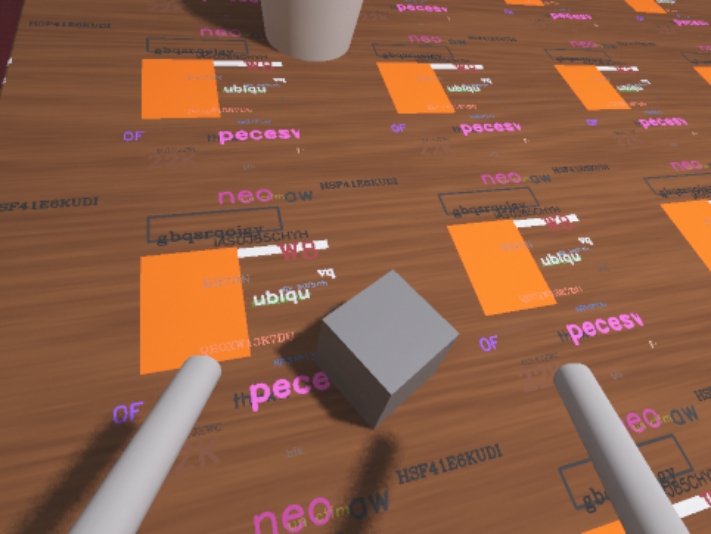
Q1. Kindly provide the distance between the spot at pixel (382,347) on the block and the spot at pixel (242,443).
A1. 66 mm.

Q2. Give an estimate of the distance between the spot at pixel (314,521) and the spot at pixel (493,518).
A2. 69 mm.

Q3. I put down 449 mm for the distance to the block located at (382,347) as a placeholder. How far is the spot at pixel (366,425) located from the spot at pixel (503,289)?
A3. 103 mm.

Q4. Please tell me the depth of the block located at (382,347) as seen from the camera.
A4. 190 mm.

